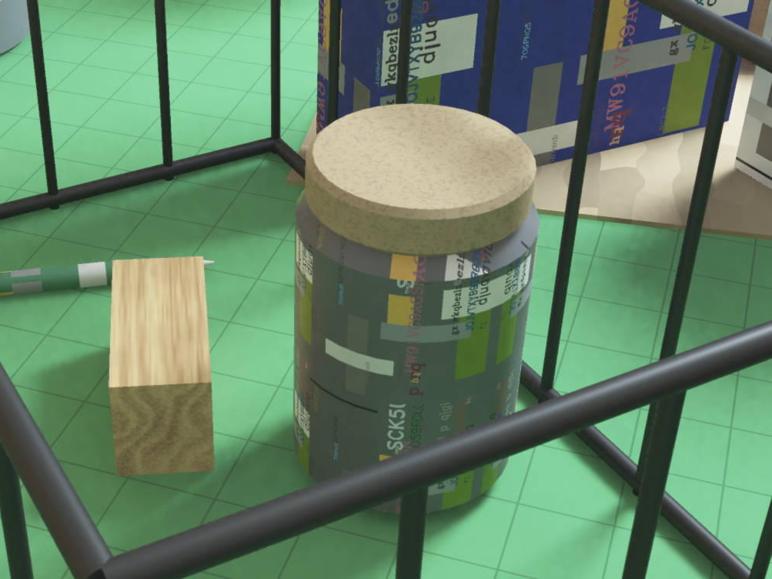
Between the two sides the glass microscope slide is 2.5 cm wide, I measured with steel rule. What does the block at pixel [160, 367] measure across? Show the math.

Depth ≈ 43.3 cm
Edges: (109, 368), (209, 363)
Apparent size = sqrt((209 - 109)^2 + (368 - 363)^2) = 100 px
Focal length ≈ 1380 px
Actual size = depth * apparent size / focal length = 43.3 * 100 / 1380 = 3.1 cm
